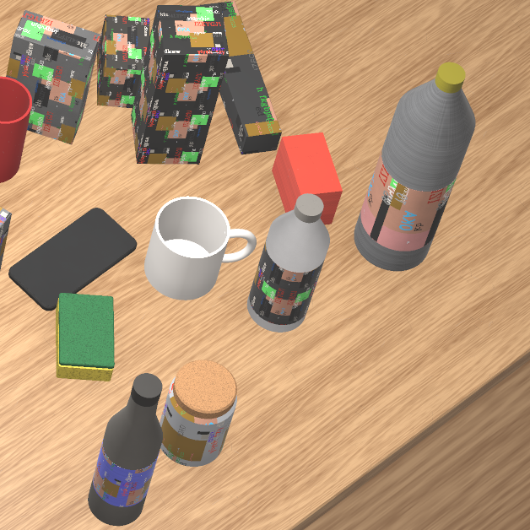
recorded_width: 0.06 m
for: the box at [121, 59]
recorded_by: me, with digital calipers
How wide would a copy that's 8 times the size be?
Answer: 0.48 m.
